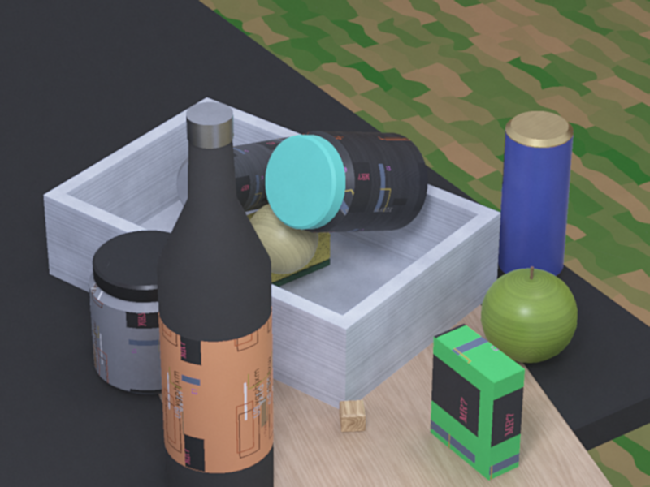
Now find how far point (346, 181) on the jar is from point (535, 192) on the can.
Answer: 0.17 m
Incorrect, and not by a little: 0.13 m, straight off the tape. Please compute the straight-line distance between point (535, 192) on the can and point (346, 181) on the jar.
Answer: 0.13 m
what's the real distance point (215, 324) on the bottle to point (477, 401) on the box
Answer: 0.17 m
